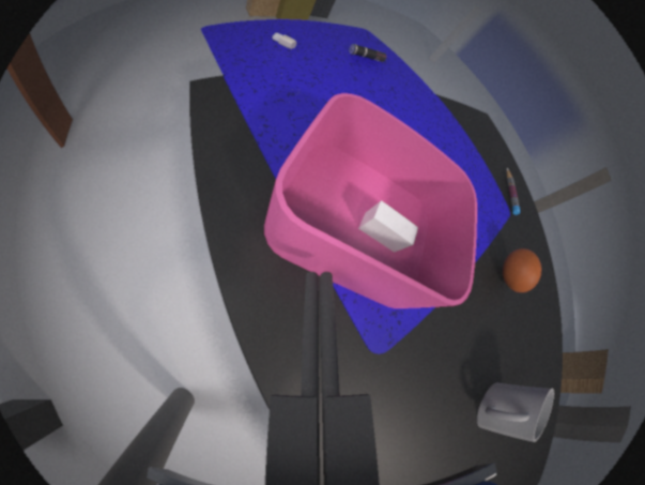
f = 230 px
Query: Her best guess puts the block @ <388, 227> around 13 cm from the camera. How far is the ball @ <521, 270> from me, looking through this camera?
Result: Around 22.7 cm.
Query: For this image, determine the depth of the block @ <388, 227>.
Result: Around 17.8 cm.
